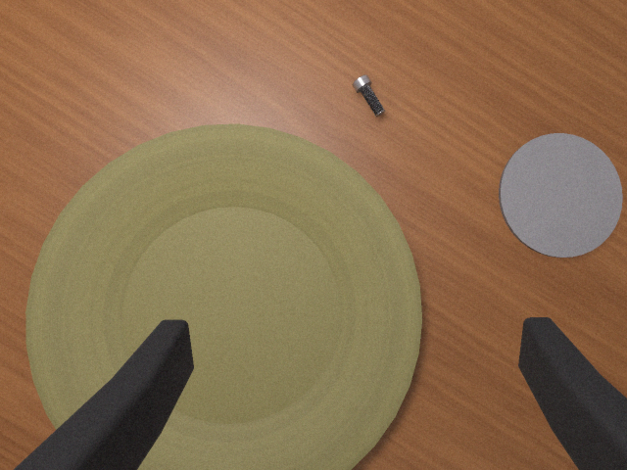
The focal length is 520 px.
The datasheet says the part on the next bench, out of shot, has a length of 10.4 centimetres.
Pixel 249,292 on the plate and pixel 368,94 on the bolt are 15.3 centimetres apart.
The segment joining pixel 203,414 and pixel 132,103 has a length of 20.9 centimetres.
